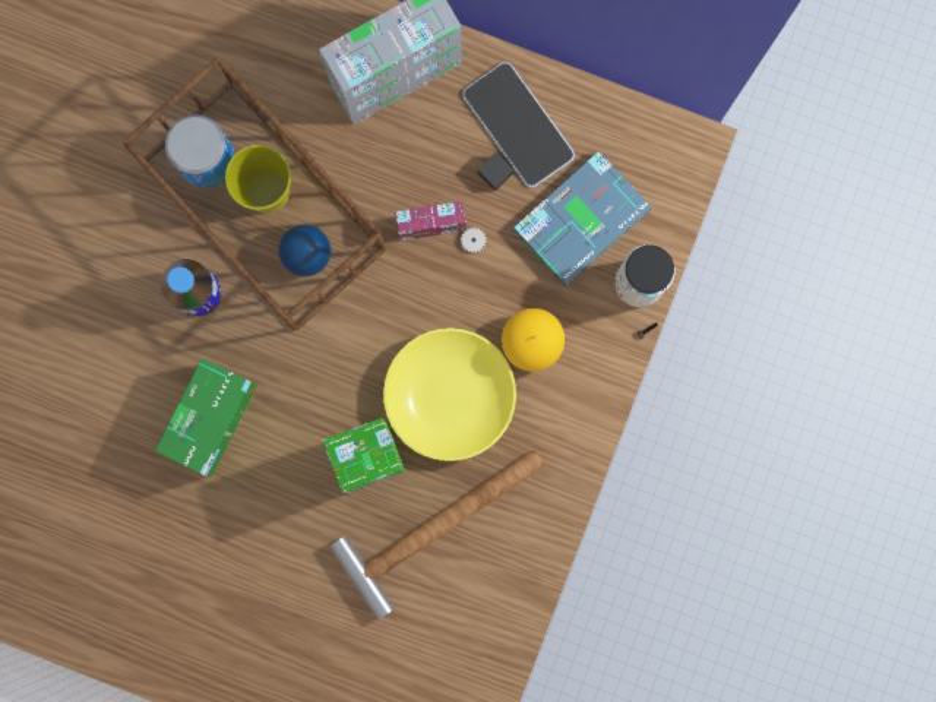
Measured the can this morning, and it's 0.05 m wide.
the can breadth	0.05 m
